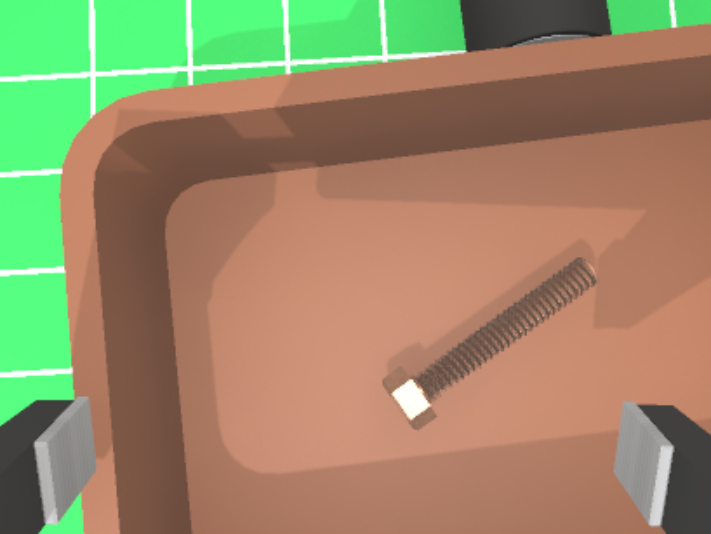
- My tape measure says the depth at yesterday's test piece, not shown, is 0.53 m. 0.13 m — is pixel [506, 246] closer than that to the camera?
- Nope
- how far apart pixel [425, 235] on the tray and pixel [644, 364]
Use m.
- My estimate is 0.06 m.
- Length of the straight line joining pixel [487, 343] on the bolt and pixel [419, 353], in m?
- About 0.02 m apart.
